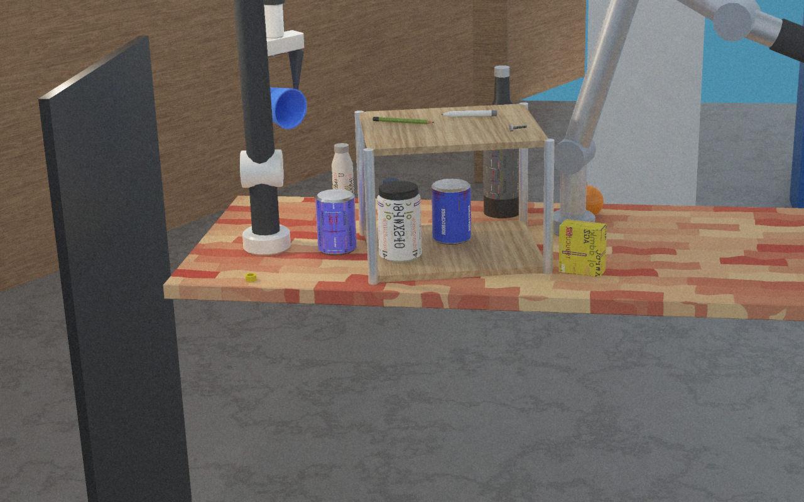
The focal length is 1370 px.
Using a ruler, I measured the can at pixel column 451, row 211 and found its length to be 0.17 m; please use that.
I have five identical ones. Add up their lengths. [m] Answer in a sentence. It works out to 0.85 m.
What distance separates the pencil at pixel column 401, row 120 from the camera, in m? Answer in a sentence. It's 3.49 m away.
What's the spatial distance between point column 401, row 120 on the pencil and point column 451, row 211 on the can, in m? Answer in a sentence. I get 0.27 m.
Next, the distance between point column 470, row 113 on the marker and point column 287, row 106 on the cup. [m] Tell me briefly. 0.84 m
